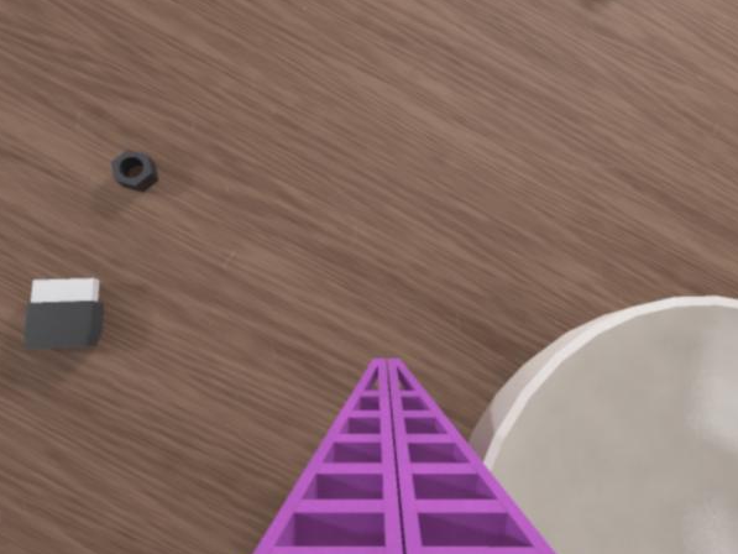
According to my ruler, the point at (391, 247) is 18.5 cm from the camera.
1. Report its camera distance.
18.5 cm
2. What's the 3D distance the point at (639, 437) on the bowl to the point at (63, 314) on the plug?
about 26 cm
